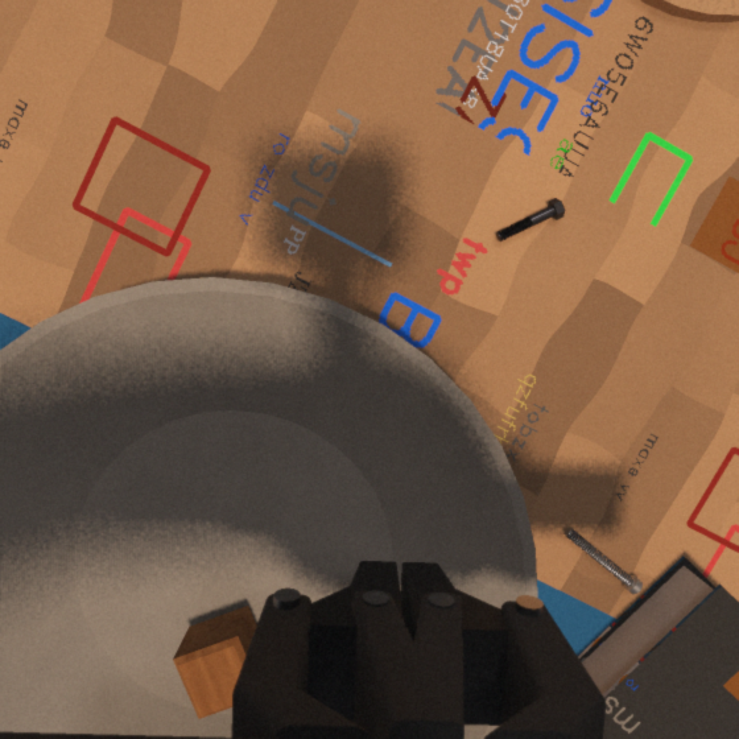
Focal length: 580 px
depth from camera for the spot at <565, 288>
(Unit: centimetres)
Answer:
15.6 centimeters
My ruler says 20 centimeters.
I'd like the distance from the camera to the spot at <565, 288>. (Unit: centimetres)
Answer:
20 centimeters
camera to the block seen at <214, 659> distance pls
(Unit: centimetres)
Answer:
18.3 centimeters
